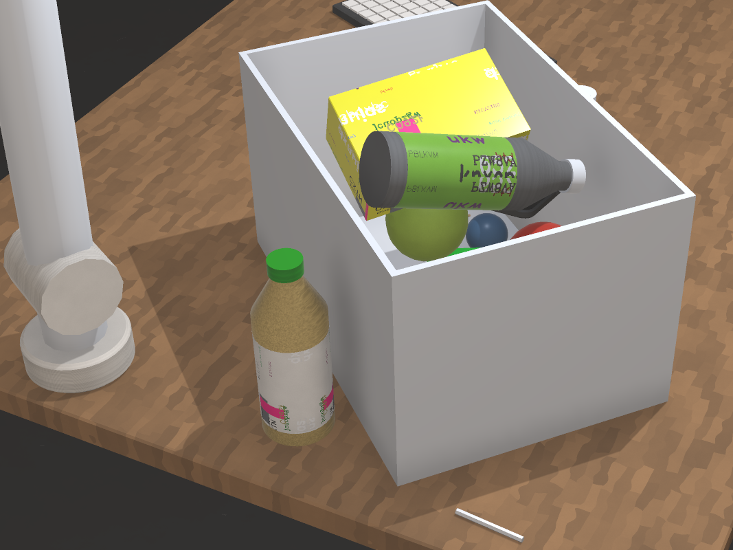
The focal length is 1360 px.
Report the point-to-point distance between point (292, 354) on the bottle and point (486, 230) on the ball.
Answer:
Around 12.5 inches.
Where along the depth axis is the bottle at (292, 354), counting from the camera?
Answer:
Around 43.9 inches.
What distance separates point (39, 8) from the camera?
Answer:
Around 41.2 inches.
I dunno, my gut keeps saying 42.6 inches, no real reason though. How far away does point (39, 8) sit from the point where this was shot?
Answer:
Around 41.2 inches.
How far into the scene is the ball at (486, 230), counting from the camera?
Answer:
Around 53.4 inches.
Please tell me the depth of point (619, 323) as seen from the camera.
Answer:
Around 44.3 inches.
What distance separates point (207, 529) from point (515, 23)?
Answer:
Around 40.3 inches.
